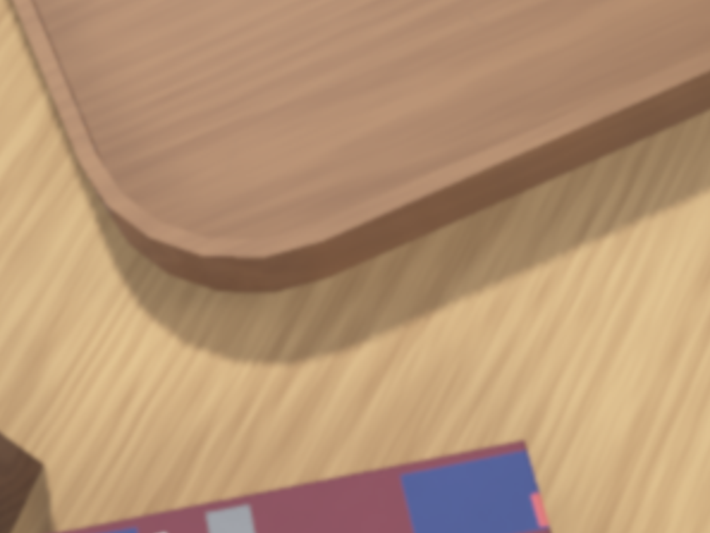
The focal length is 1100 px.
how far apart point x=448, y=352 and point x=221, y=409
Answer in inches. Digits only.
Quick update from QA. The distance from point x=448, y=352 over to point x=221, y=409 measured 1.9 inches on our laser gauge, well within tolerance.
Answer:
1.9
